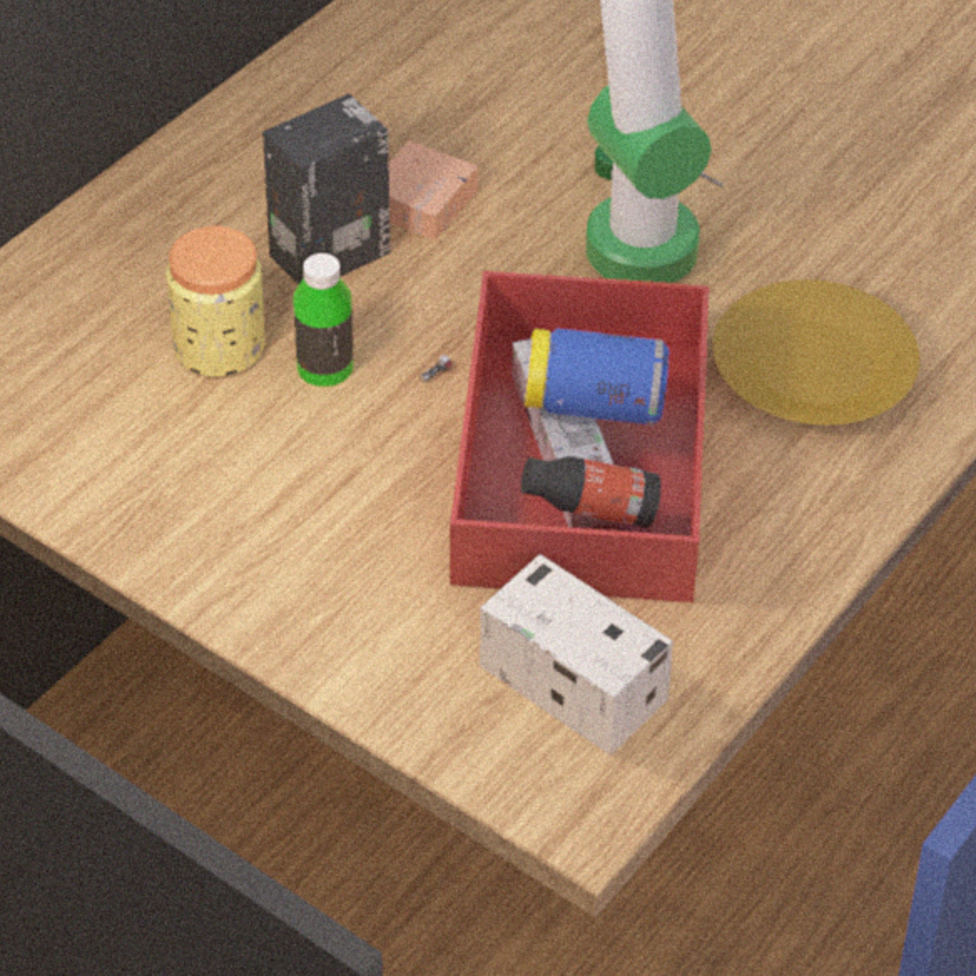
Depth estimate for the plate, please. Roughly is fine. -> about 2.5 metres
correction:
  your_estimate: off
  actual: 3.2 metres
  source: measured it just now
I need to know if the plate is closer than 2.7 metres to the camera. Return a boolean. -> false
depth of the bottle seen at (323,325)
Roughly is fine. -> about 3.1 metres
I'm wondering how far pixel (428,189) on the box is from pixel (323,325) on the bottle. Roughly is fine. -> about 0.3 metres
